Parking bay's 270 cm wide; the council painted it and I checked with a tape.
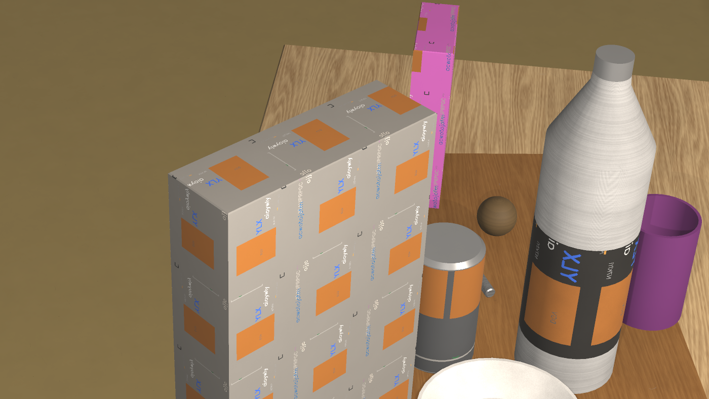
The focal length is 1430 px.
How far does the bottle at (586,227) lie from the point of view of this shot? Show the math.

True size ~ 8.6 cm
Opposite edges: (535, 207), (640, 228)
Apparent size = sqrt((640 - 535)**2 + (228 - 207)**2) = 107 px
Depth = focal length * true size / apparent size = 1430 * 8.6 / 107 = 114.9 cm
